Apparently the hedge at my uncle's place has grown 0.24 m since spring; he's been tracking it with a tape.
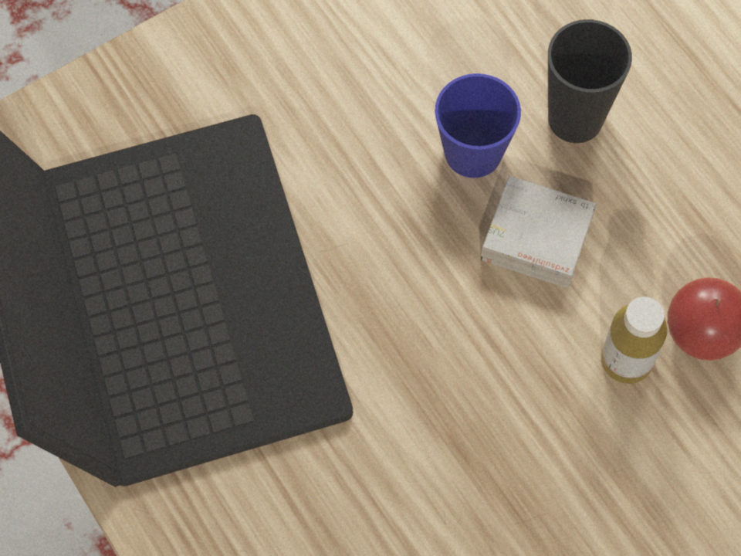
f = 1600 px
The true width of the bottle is 0.04 m.
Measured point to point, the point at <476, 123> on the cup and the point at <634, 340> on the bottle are 0.28 m apart.
